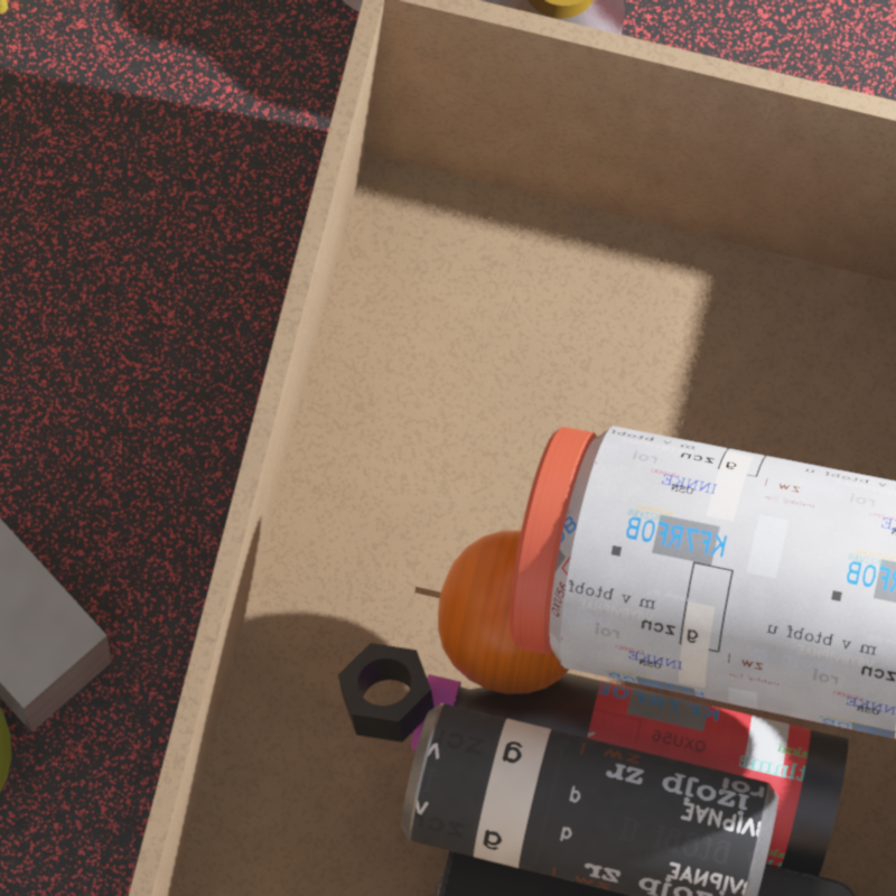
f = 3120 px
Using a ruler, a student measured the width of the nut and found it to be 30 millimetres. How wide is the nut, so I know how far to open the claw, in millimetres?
30 millimetres
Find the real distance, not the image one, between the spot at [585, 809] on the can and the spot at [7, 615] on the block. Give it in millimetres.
220 millimetres
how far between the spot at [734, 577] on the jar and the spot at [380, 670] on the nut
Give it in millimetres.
168 millimetres
